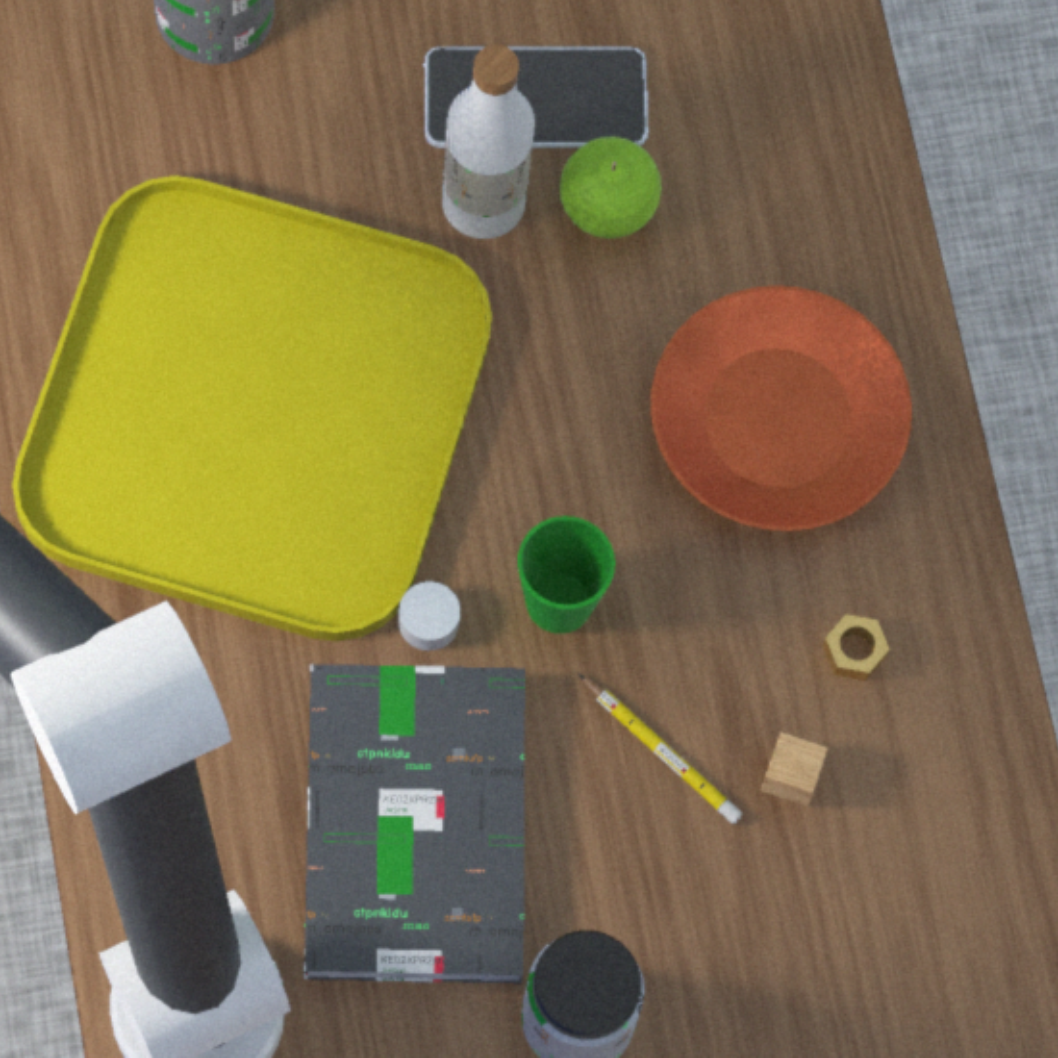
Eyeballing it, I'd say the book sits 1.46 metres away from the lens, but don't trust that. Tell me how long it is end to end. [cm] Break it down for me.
Distance ~ 291.9 cm
Opposite edges: (413, 979), (419, 666)
Size in the image = sqrt((419 - 413)**2 + (979 - 666)**2) = 313 px
Focal length ~ 4310 px
Actual size = distance * size in the image / focal length = 291.9 * 313 / 4310 = 21.2 cm
